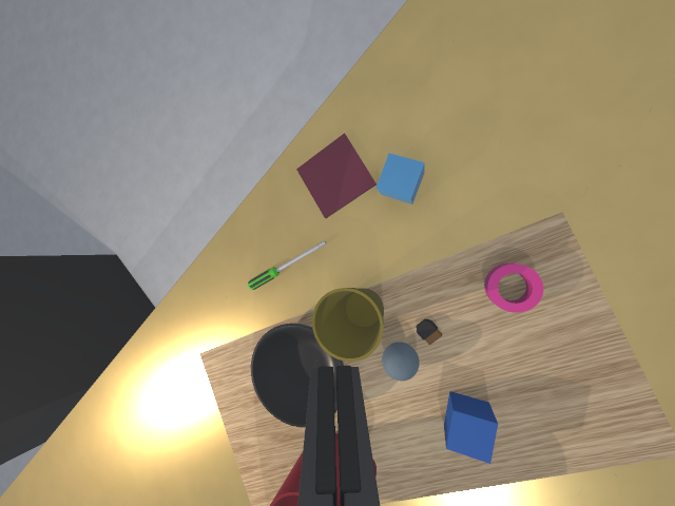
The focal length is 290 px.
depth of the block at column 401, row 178 314 mm.
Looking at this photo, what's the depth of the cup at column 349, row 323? 364 mm.
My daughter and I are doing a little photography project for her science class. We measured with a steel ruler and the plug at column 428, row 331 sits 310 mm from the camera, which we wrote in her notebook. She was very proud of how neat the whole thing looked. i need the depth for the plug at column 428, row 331 310 mm.
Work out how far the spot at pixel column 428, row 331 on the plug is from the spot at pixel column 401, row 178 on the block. 165 mm.
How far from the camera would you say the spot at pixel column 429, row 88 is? 316 mm.
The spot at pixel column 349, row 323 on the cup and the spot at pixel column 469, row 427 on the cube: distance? 153 mm.
